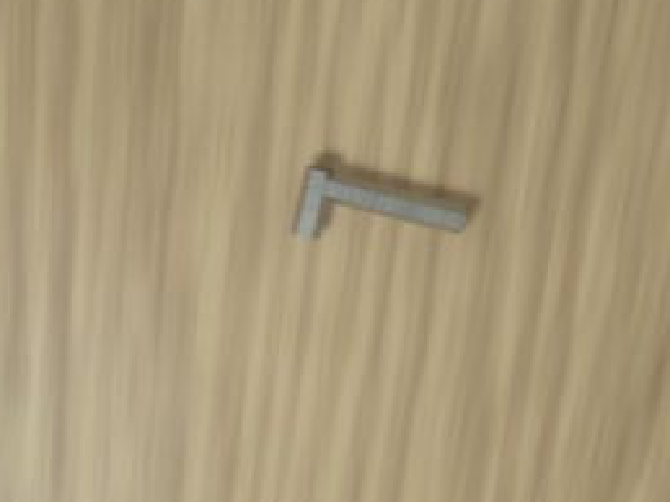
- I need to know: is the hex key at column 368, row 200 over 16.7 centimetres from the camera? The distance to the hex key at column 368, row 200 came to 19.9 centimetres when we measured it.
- yes
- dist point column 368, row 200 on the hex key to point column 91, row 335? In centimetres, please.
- around 6.5 centimetres
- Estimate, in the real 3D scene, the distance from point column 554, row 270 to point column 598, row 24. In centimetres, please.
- around 4.8 centimetres
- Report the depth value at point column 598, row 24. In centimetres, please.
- around 19.3 centimetres
